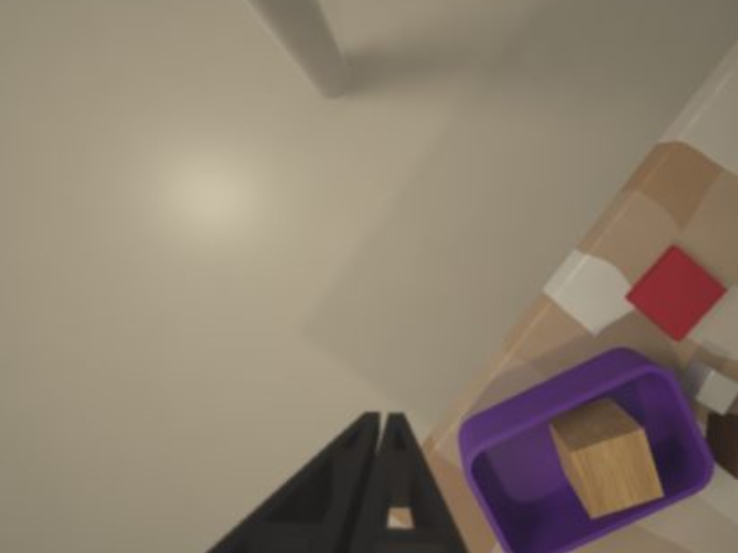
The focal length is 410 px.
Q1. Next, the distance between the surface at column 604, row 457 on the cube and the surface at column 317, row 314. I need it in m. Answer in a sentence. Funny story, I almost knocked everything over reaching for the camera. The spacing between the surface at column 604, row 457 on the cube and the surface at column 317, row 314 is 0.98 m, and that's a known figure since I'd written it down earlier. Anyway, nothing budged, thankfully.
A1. Measured point to point, the surface at column 604, row 457 on the cube and the surface at column 317, row 314 are 0.98 m apart.

